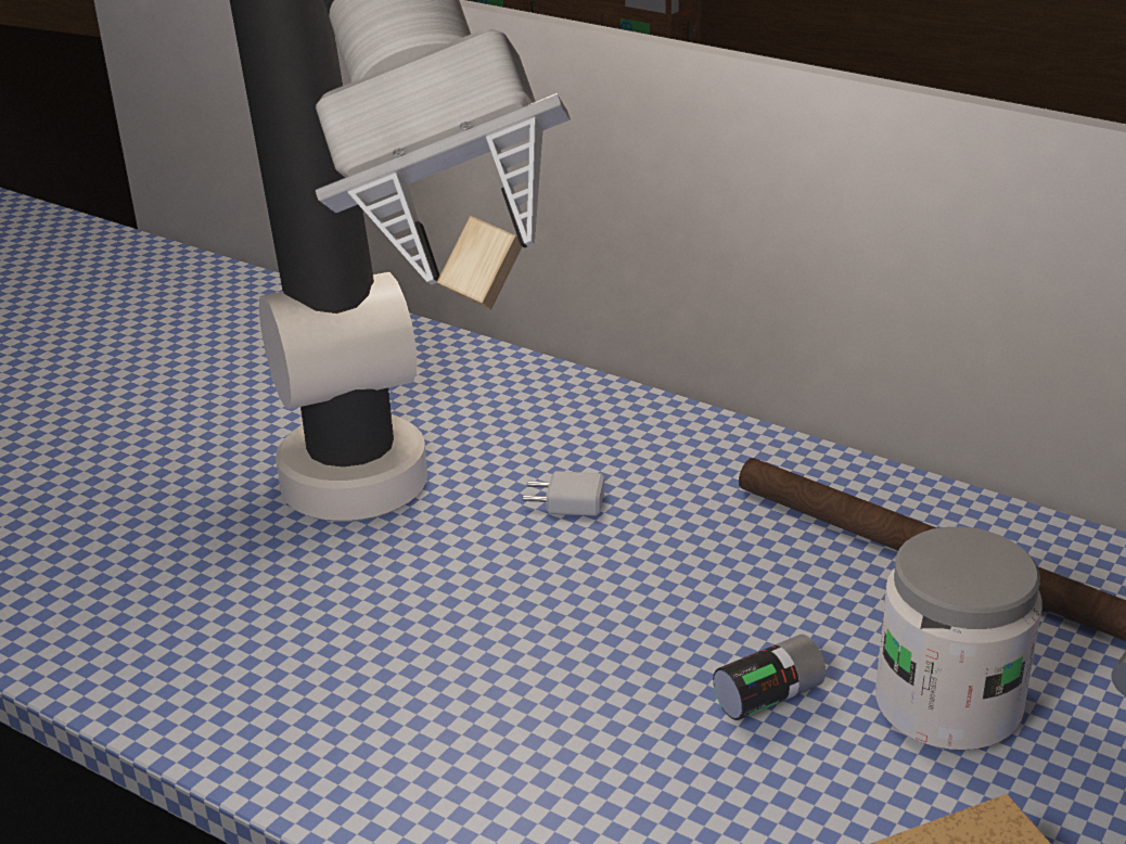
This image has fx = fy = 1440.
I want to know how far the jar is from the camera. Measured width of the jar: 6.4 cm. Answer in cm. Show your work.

Physical span = 6.4 cm (as stated)
Opposite edges: (882, 628), (1034, 647)
Apparent span = √((1034 − 882)² + (647 − 628)²) = 153 px
Depth = focal length × physical span ÷ apparent span = 1440 × 6.4 ÷ 153 = 60.2 cm
